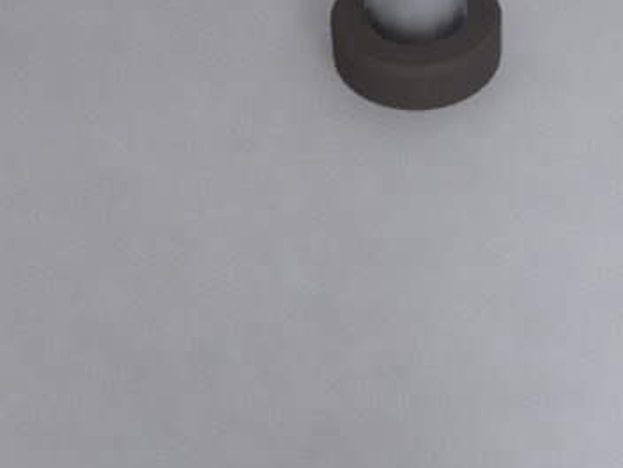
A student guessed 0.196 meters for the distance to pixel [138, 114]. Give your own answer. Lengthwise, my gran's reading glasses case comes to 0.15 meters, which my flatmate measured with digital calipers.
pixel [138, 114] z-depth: 0.88 meters
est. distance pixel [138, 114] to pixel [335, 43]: 0.12 meters
